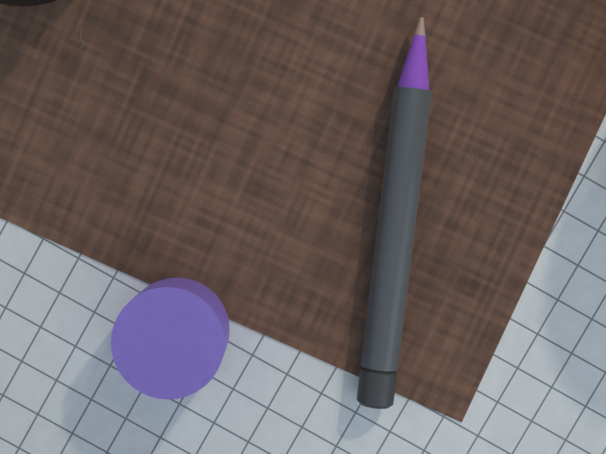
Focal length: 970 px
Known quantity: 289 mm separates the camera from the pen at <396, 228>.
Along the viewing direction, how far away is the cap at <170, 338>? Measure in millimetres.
279 mm
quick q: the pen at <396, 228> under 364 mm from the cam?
Yes
